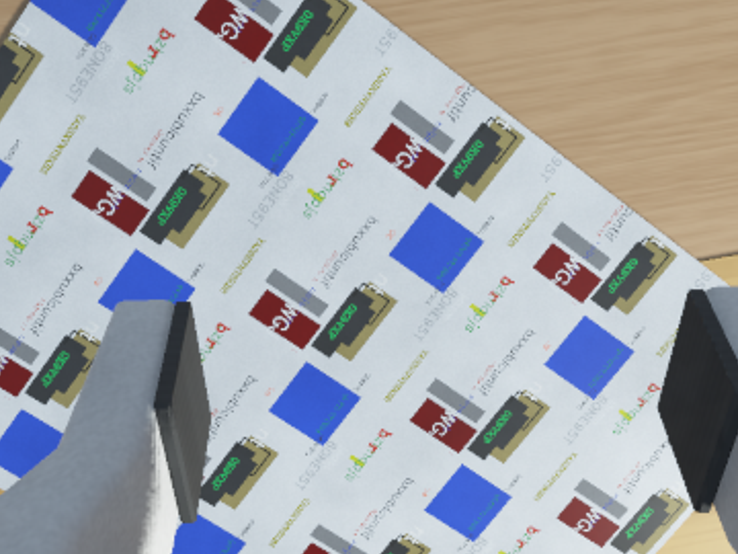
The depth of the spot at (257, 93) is 28.9 cm.
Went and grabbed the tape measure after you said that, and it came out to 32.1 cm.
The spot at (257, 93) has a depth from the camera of 32.1 cm.
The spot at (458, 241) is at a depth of 34.6 cm.
